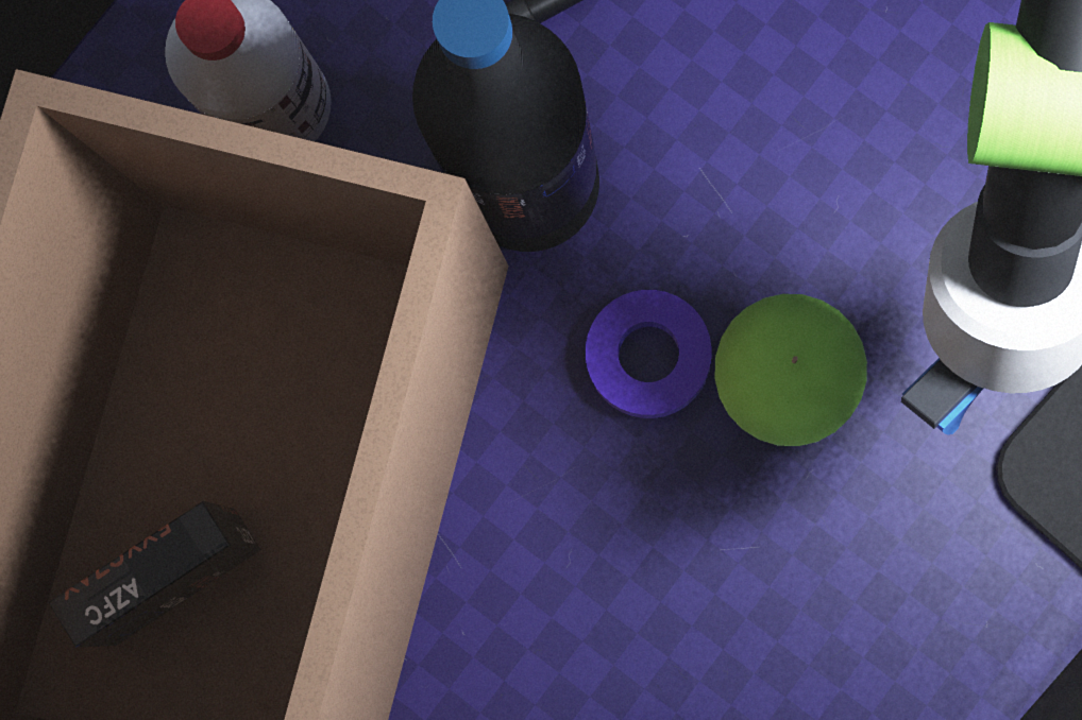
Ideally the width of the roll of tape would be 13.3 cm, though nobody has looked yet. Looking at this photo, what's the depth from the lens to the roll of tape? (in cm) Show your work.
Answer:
Actual size ~ 6.5 cm
Edges: (586, 354), (710, 354)
Size in the image = 710 - 586 = 124 px
Focal length ~ 2050 px
Depth = focal length * actual size / size in the image = 2050 * 6.5 / 124 = 107.5 cm
